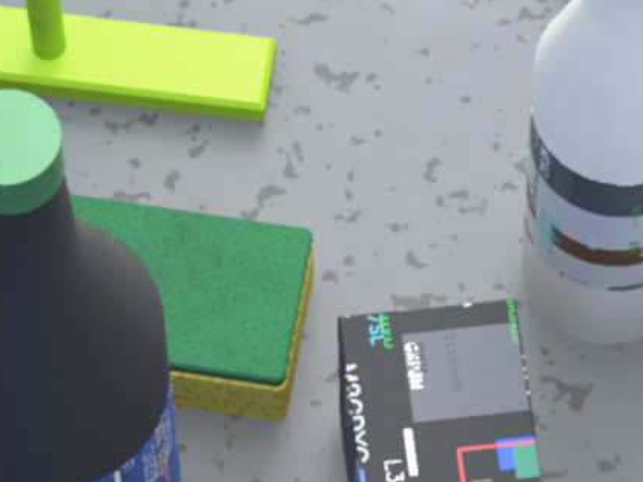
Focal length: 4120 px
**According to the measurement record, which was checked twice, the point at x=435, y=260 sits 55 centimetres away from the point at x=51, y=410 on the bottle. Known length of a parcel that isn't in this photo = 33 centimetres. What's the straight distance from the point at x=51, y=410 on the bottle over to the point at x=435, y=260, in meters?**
0.55 meters

